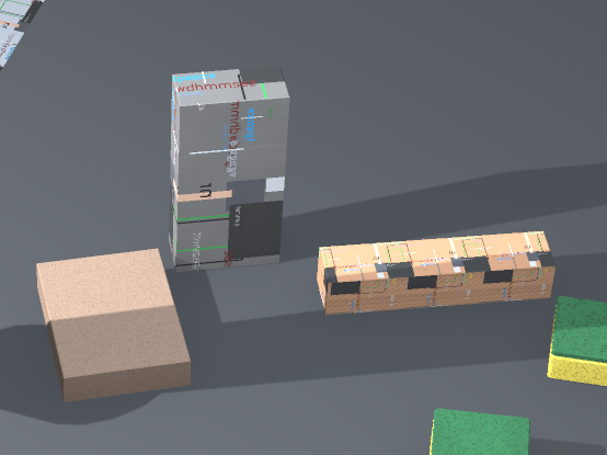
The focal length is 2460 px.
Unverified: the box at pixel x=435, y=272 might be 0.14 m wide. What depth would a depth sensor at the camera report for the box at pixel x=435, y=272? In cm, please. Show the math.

Actual size ~ 5.3 cm
Opposite edges: (433, 239), (438, 305)
Apparent size = sqrt((438 - 433)**2 + (305 - 239)**2) = 66 px
Distance from the camera = focal length * actual size / apparent size = 2460 * 5.3 / 66 = 197.5 cm
